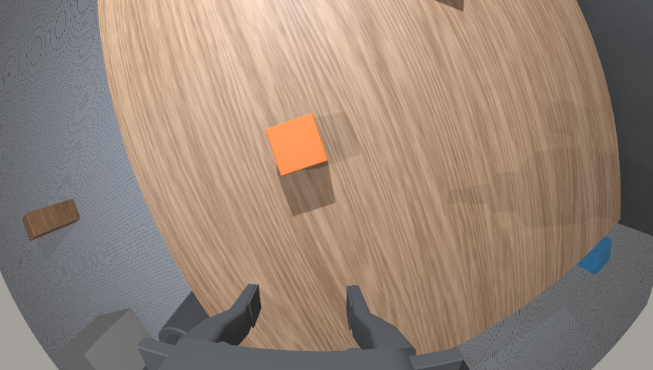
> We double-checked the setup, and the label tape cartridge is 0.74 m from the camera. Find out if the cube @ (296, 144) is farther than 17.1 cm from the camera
Yes.
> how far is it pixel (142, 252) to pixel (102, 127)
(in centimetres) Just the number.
79.2
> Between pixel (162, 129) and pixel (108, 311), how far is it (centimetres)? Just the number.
206.5
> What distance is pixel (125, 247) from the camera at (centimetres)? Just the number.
125.1
